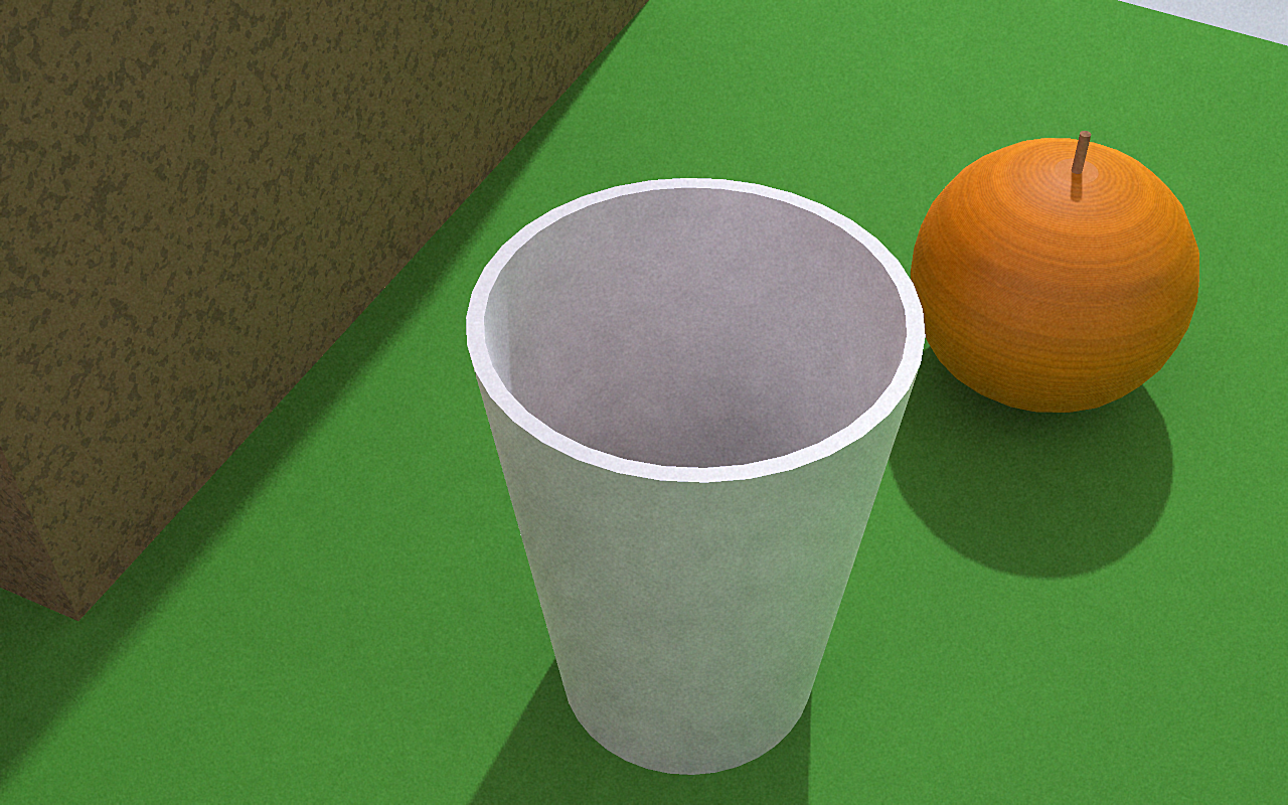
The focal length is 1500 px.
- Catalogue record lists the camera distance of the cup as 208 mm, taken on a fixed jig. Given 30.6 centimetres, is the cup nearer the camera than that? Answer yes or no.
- Yes
